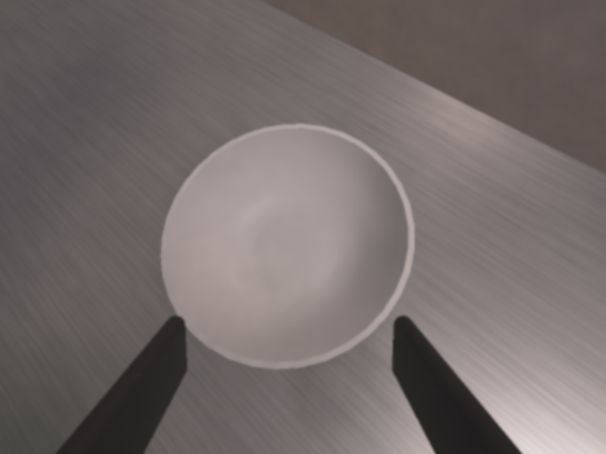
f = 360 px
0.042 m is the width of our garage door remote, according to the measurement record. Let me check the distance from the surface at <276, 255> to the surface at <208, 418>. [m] 0.103
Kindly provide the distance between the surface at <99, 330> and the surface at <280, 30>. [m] 0.275
